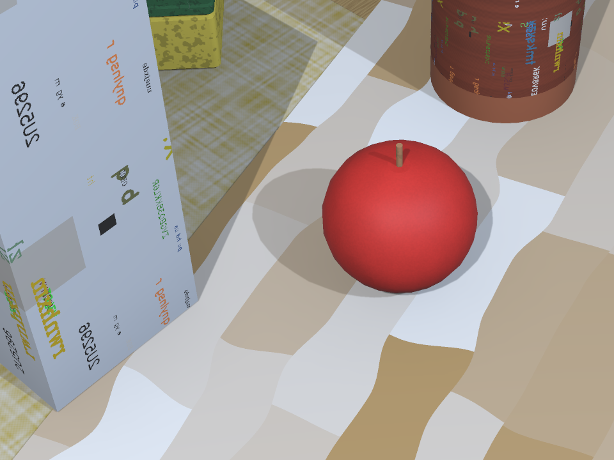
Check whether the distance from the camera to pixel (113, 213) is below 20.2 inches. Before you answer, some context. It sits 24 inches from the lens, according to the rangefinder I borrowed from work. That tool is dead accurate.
No
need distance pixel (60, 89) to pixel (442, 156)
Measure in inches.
8.2
